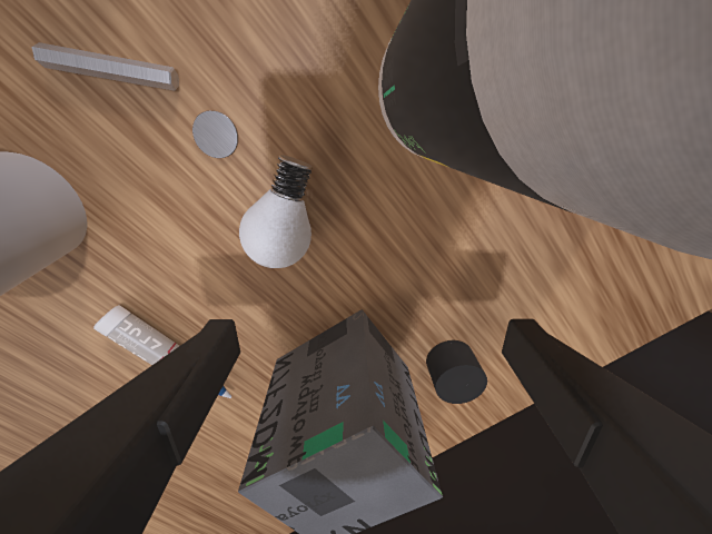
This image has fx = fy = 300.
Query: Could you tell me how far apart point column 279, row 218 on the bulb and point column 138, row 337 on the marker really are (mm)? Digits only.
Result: 126
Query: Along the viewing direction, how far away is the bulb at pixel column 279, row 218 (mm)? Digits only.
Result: 141
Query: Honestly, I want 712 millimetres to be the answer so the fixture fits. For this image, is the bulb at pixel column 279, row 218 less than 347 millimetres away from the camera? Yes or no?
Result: Yes.
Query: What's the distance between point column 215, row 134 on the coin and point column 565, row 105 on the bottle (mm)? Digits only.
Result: 160
